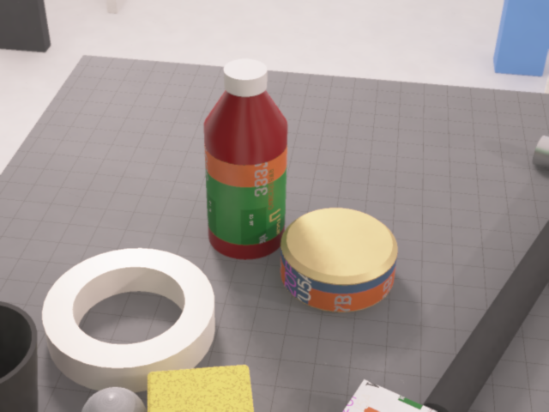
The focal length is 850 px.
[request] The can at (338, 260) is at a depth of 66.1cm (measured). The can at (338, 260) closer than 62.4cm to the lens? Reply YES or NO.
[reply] NO
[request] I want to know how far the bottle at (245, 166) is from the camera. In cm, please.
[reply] The camera sees the bottle at (245, 166) at a depth of 66cm.
